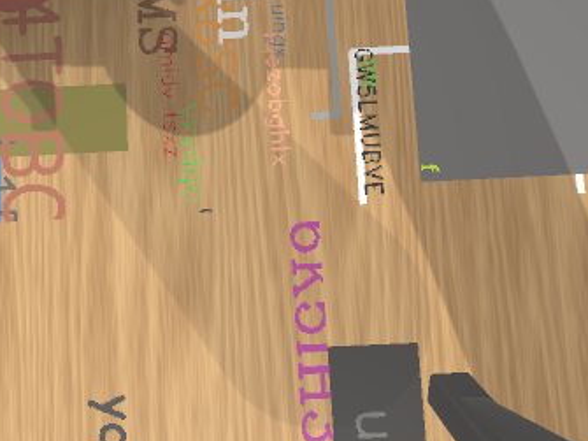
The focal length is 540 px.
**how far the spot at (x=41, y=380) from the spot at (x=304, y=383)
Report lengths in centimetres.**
9.7 centimetres

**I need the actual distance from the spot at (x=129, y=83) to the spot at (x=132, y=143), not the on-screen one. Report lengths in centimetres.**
2.4 centimetres

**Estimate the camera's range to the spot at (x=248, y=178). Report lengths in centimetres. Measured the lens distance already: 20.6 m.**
About 20.6 centimetres, going by the photo. Is 20.6 m a typo?

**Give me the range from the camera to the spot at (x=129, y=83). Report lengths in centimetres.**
20.4 centimetres

